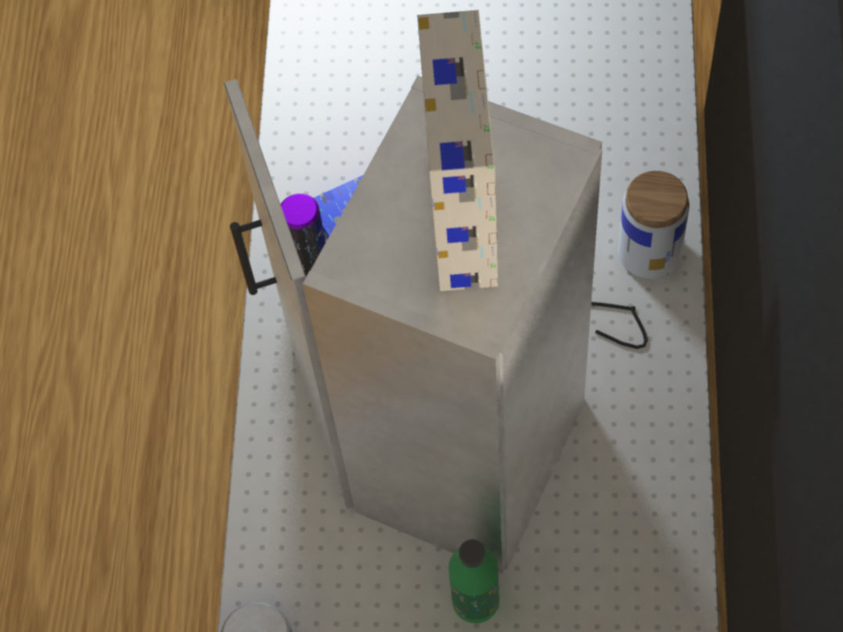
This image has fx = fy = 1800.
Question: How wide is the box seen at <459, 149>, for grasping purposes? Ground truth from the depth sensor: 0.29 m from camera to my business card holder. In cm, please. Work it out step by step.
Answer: Distance from the camera ≈ 152.8 cm
Endpoints: (428, 152), (492, 147)
Span in the image = √((492 − 428)² + (152 − 147)²) = 64 px
Physical span = distance from the camera × span in the image ÷ focal length = 152.8 × 64 ÷ 1800 = 5.4 cm
